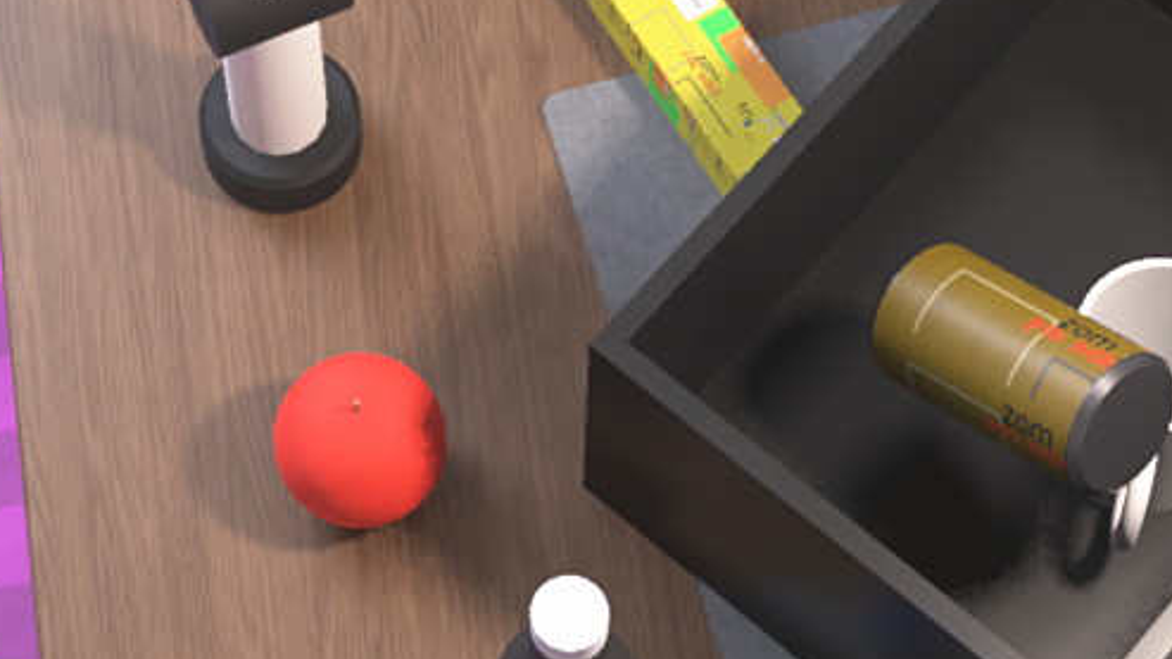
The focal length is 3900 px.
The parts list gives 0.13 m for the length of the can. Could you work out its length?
0.13 m.

